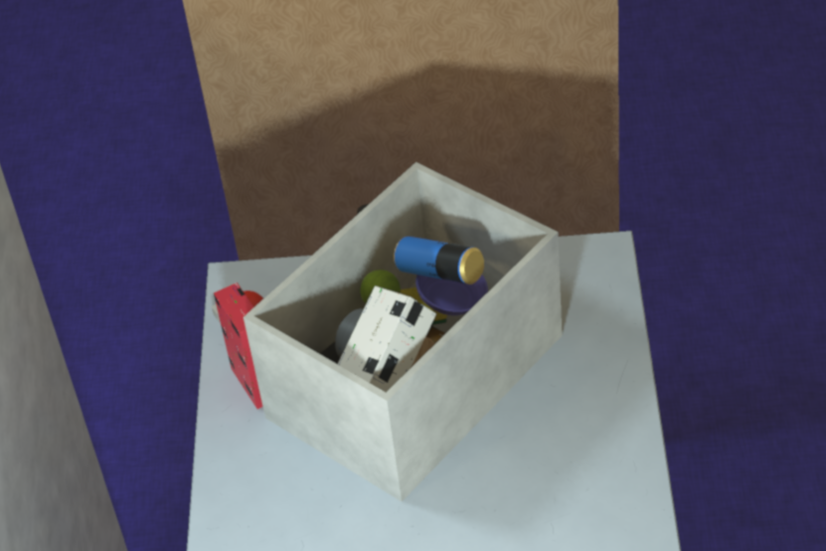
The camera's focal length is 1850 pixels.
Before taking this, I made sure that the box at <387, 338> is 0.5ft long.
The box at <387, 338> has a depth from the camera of 9.9ft.
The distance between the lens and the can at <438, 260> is 10.4ft.
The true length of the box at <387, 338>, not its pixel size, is 0.5ft.
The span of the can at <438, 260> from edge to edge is 0.2ft.
